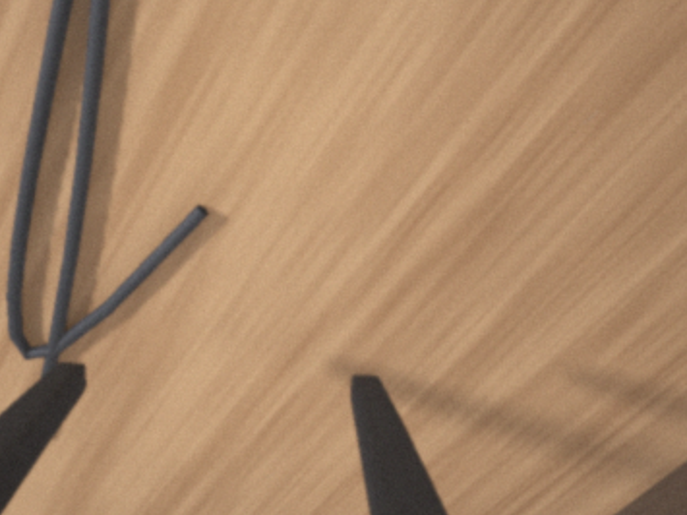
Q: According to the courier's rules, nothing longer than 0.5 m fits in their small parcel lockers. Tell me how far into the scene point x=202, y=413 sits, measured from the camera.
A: About 0.199 m.
